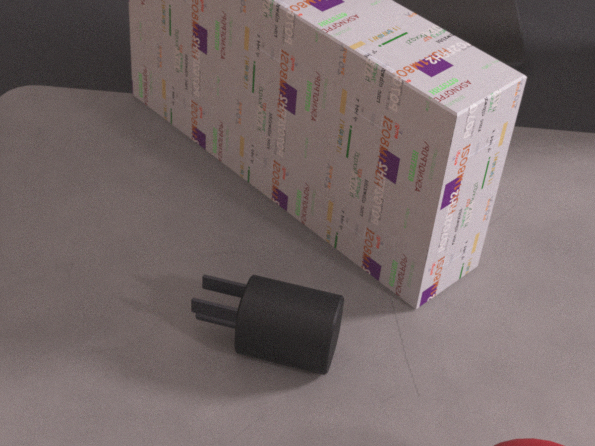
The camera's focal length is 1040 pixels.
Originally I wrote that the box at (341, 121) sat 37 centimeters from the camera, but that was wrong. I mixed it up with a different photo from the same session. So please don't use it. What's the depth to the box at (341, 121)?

The camera is 40 centimeters from the box at (341, 121).

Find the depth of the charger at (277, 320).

The depth is 37.2 centimeters.

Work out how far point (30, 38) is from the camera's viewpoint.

Roughly 54.4 centimeters from the viewpoint.

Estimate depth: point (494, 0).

59.1 centimeters or so.

